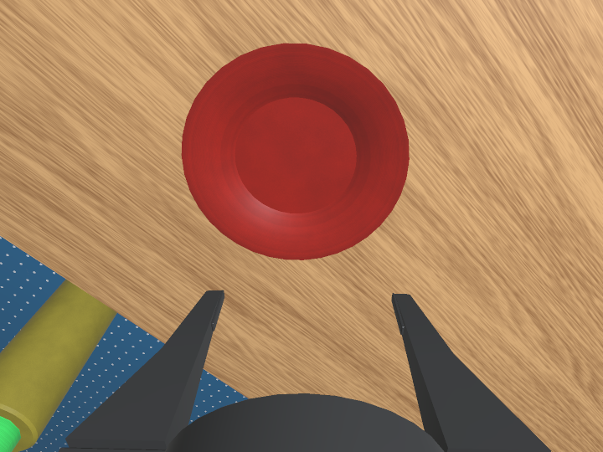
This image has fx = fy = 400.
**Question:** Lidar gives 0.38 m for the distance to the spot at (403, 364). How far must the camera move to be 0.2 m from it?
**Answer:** 0.18 m

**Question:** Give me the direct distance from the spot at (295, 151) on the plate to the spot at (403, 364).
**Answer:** about 0.236 m

